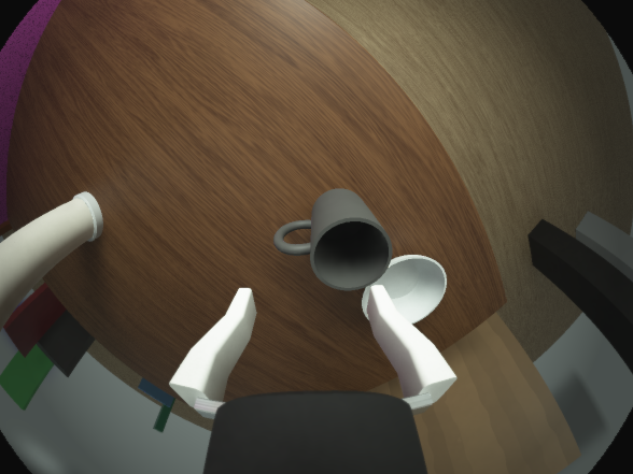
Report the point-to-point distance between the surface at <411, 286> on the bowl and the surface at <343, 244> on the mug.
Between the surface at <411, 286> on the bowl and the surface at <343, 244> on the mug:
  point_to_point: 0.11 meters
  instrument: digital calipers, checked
0.11 meters
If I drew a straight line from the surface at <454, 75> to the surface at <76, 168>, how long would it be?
1.174 meters
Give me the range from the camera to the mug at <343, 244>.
0.217 meters
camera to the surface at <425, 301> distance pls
0.244 meters
